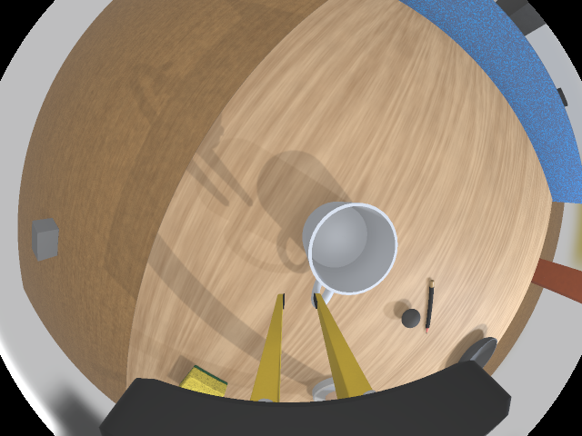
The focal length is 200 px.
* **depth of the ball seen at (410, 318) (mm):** 245
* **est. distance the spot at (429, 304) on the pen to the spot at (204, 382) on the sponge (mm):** 425
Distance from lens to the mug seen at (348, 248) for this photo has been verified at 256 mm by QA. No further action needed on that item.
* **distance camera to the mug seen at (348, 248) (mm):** 256
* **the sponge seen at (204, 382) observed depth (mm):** 251
